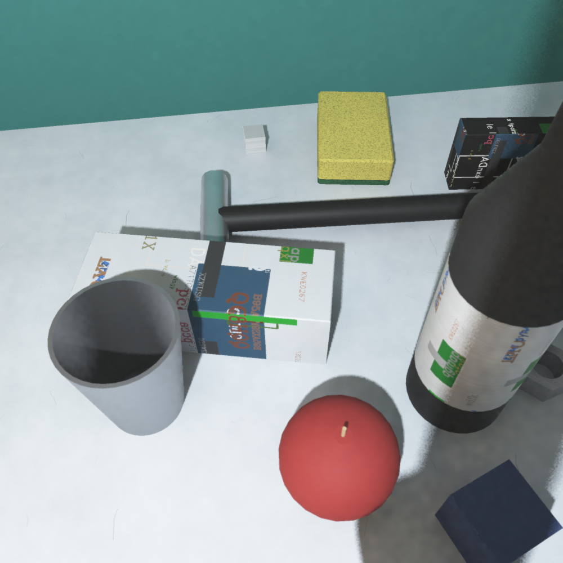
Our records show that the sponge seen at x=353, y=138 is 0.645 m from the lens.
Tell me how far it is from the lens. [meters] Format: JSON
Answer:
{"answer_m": 0.645}
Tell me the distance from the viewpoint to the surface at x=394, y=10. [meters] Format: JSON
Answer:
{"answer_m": 0.923}
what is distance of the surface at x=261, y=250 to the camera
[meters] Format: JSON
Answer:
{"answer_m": 0.502}
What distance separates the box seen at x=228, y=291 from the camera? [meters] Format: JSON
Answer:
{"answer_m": 0.475}
